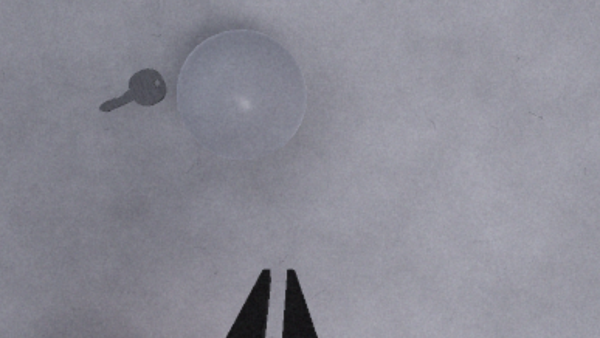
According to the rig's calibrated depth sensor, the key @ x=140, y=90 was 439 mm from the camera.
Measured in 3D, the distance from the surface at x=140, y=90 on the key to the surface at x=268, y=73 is 135 mm.
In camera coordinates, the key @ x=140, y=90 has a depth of 439 mm.
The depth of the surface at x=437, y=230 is 429 mm.
